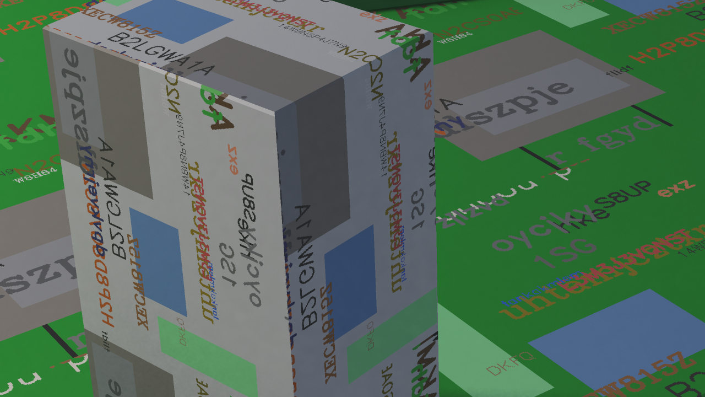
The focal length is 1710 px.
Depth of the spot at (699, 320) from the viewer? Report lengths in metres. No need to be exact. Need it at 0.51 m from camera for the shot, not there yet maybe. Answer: 0.64 m
